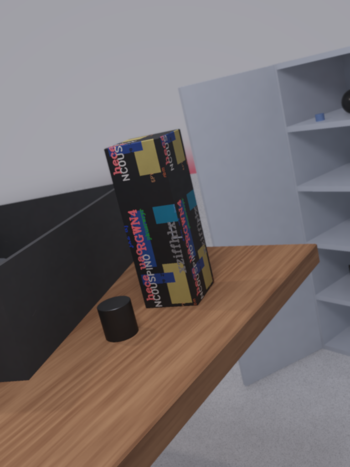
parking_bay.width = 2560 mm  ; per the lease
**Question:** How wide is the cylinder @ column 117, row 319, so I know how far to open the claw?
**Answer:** ~37 mm.

